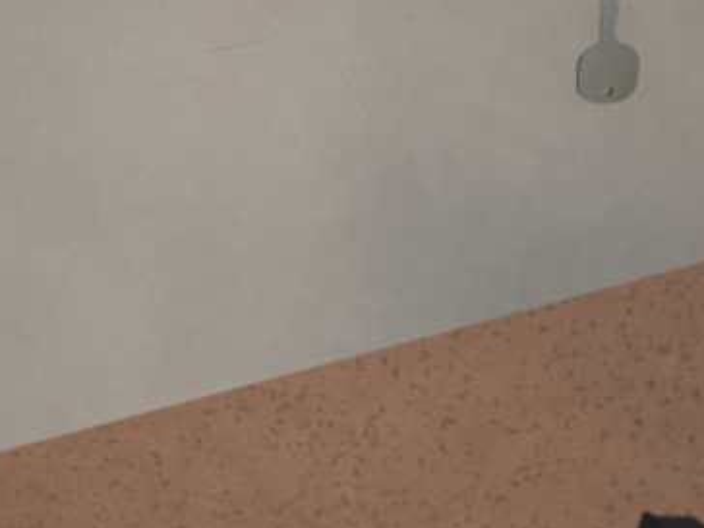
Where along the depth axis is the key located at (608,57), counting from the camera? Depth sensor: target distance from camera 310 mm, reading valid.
The key located at (608,57) has a depth from the camera of 310 mm.
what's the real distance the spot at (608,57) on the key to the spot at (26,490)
The spot at (608,57) on the key and the spot at (26,490) are 1207 mm apart.
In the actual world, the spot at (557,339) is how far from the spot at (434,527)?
Going straight from the spot at (557,339) to the spot at (434,527) covers 368 mm.
